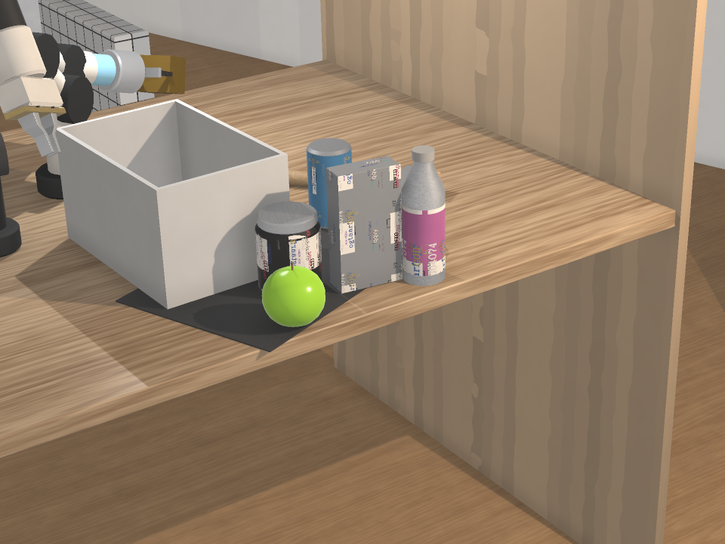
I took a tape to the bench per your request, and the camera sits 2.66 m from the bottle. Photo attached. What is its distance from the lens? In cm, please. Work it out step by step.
Distance from the camera ≈ 266.0 cm (as stated)
There's nothing to calculate: the depth is 266.0 cm.
